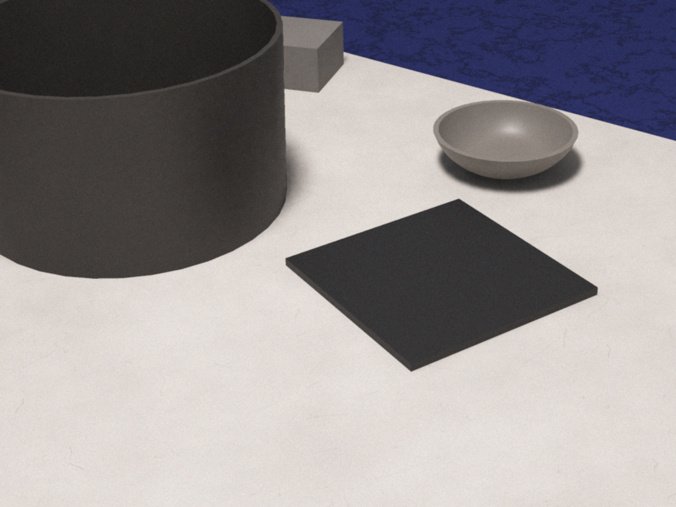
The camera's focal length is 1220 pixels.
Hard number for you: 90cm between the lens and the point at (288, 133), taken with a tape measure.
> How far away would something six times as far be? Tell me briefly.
Going by the figure you gave, it's 540cm.
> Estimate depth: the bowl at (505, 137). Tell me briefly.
Depth: 87cm.
